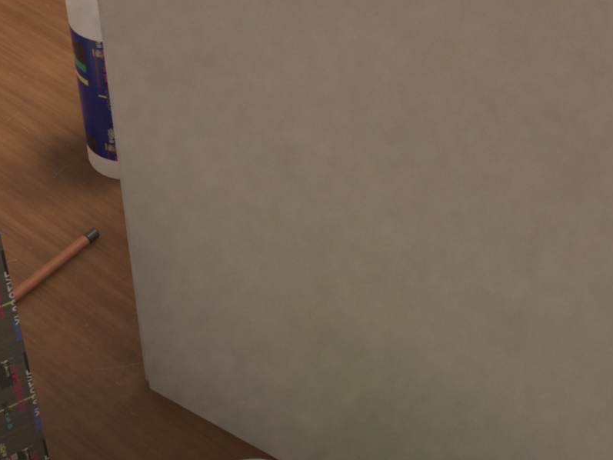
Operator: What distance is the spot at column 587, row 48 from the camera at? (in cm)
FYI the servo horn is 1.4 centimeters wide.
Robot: 40.1 centimeters
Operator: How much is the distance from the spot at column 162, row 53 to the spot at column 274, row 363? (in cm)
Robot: 16.6 centimeters
